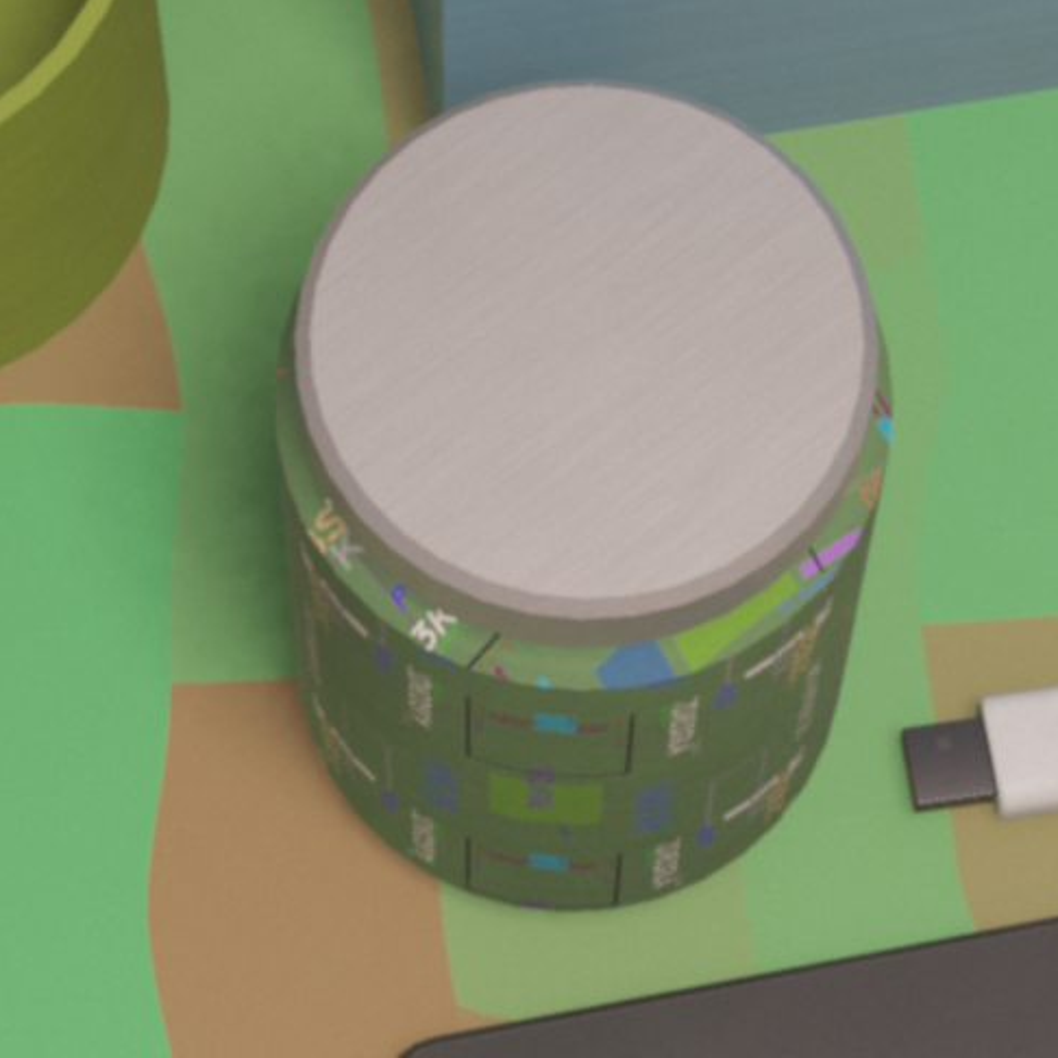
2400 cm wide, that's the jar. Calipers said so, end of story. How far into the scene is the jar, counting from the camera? 66 cm
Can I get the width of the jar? Roughly 7.8 cm. The 2400 cm figure must have the wrong number or unit.
